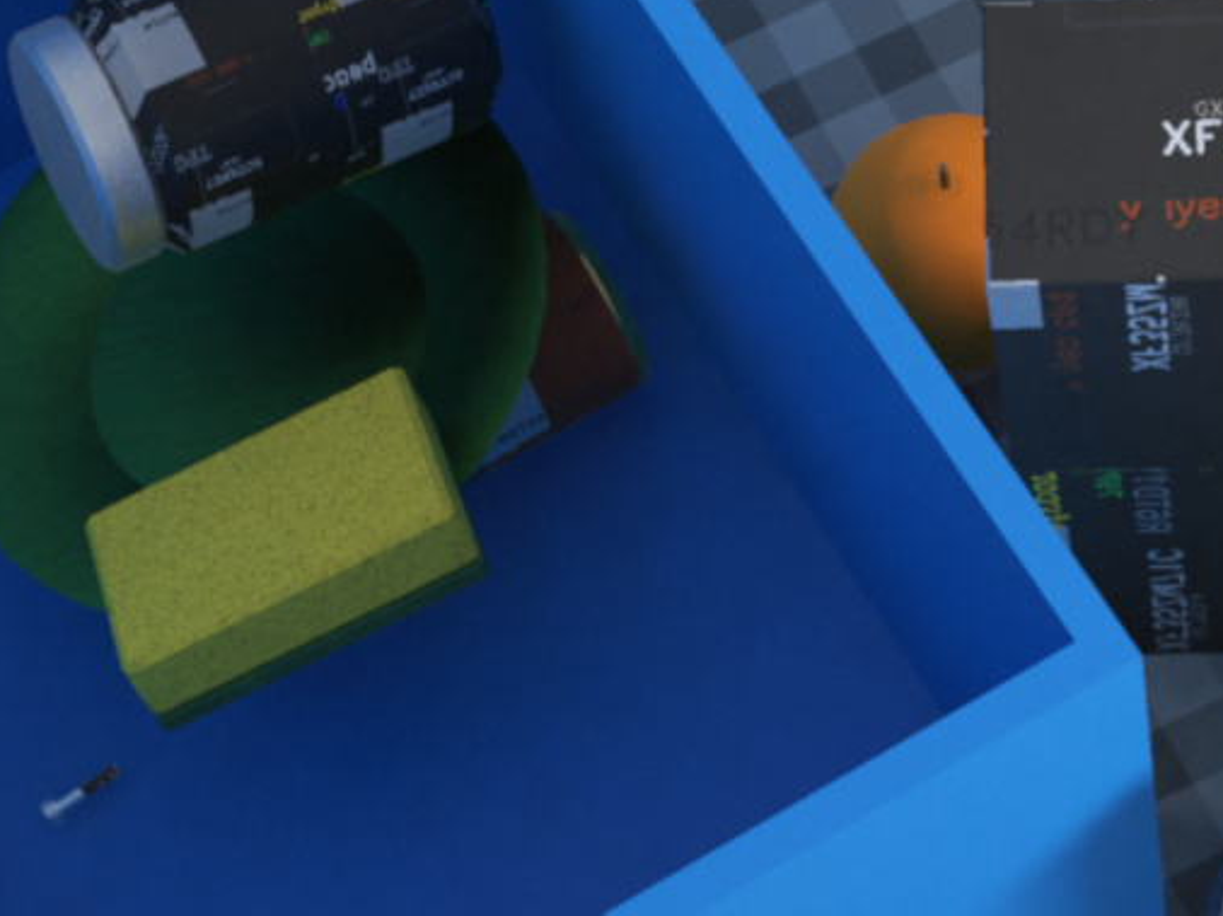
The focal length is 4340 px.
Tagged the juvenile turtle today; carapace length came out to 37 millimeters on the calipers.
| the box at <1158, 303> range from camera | 932 millimeters |
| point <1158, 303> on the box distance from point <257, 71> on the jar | 237 millimeters |
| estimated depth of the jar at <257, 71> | 1055 millimeters |
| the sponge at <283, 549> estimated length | 90 millimeters |
